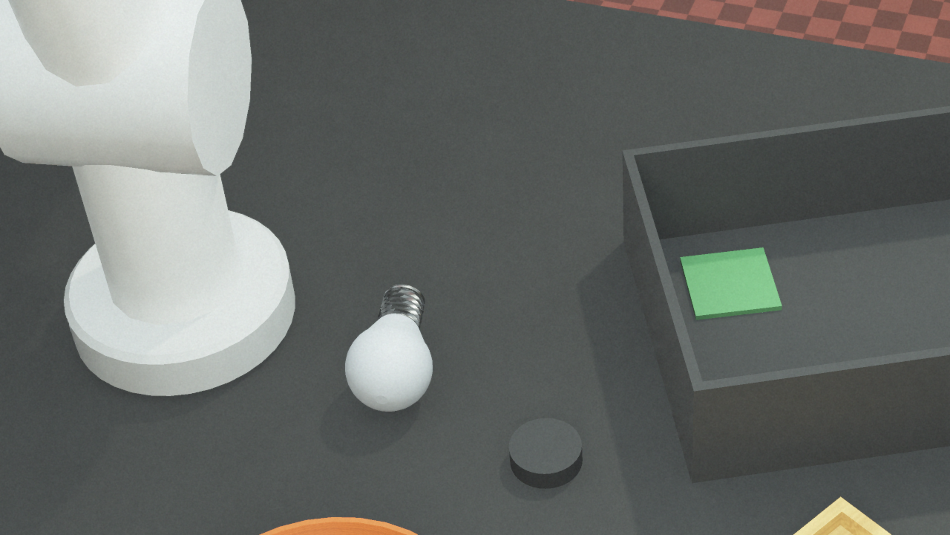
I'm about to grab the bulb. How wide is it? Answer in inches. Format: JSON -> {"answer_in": 1.7}
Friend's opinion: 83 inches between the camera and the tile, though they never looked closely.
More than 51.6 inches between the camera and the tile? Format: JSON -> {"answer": false}
